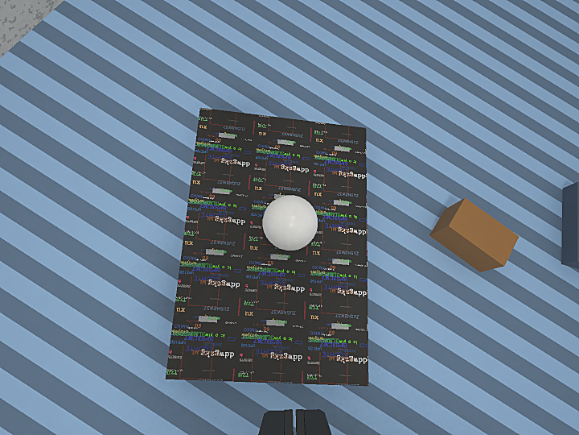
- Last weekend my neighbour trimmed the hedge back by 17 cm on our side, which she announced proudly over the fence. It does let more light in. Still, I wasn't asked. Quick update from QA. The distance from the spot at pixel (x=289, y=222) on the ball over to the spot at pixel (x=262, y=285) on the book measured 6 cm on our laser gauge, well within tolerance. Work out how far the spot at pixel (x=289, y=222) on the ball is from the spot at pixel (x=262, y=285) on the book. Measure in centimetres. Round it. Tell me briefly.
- No need to estimate: it's 6 cm.
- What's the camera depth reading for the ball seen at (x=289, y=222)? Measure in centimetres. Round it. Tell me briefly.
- It's 29 cm away.
